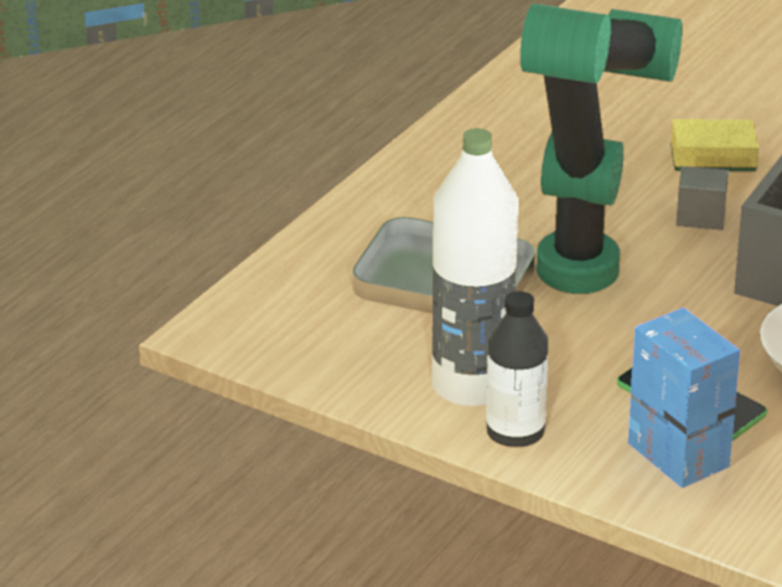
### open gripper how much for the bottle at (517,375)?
0.06 meters

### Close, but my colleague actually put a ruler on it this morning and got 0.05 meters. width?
0.05 meters

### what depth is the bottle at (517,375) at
2.15 meters

